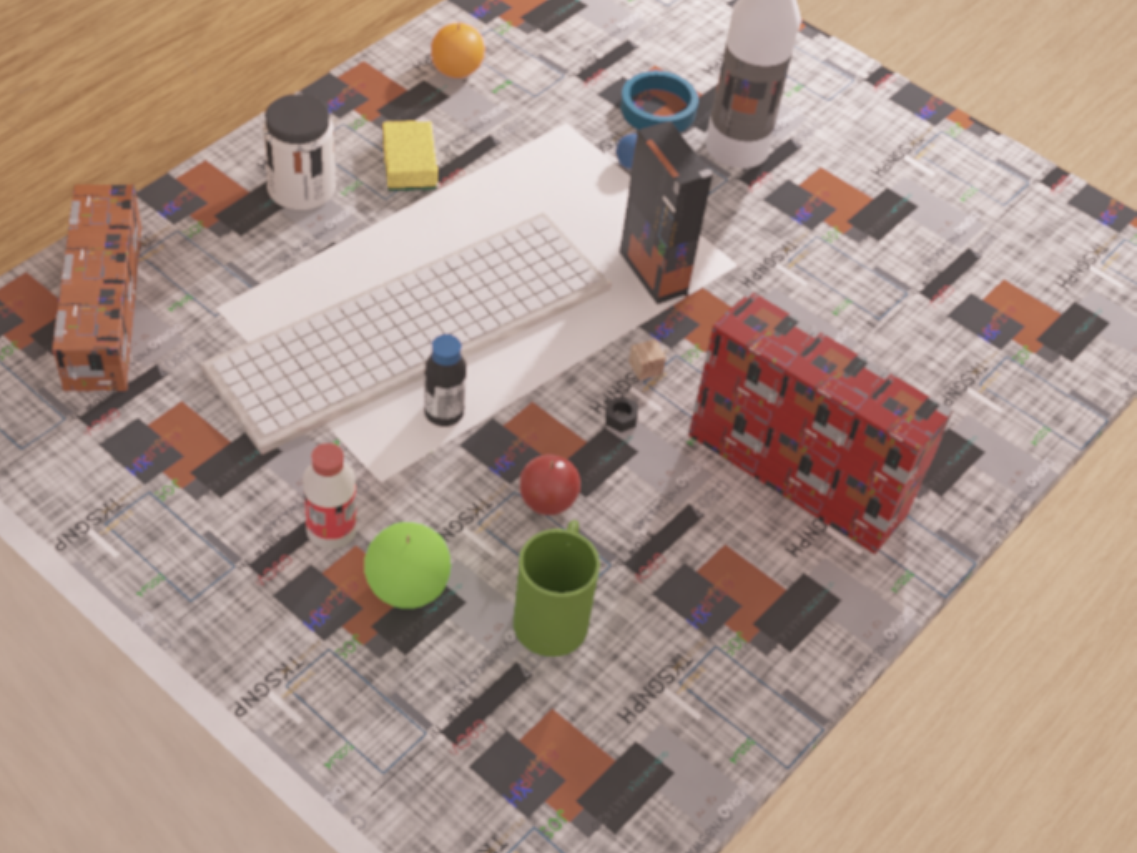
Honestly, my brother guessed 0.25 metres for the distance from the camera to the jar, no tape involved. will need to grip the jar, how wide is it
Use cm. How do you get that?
Distance from the camera ≈ 177.9 cm
Edge pixels: (265, 152), (333, 149)
Apparent span = √((333 - 265)² + (152 - 149)²) = 68 px
Focal length ≈ 1630 px
Actual span = distance from the camera · apparent span / focal length = 177.9 · 68 / 1630 = 7.4 cm
